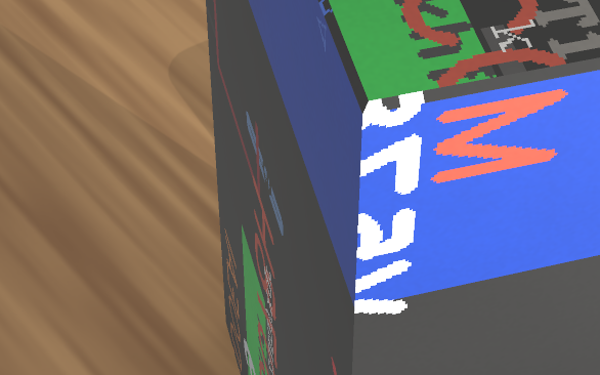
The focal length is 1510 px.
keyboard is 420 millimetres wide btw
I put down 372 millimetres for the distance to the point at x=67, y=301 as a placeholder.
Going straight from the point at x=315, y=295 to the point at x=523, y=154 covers 46 millimetres.
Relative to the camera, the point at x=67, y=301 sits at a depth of 316 millimetres.
